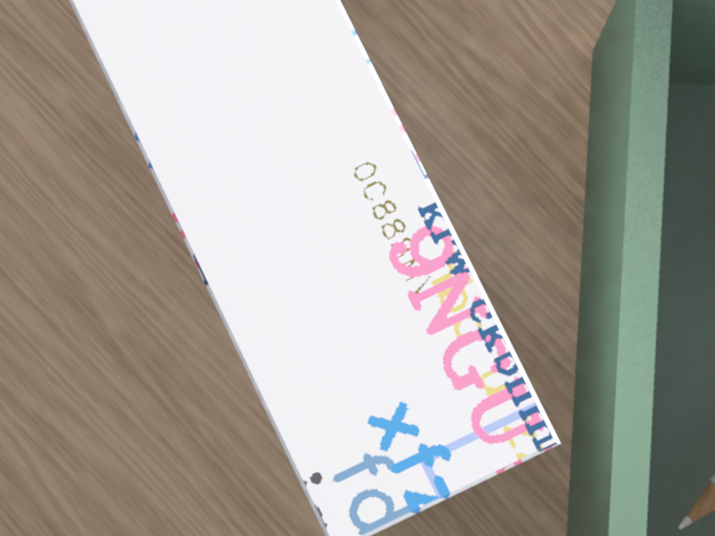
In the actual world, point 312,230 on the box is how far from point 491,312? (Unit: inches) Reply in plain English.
From point 312,230 on the box to point 491,312 it is 1.7 inches.
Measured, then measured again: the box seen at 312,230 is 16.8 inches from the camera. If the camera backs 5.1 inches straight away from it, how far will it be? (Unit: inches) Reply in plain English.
That comes to 21.9 inches.
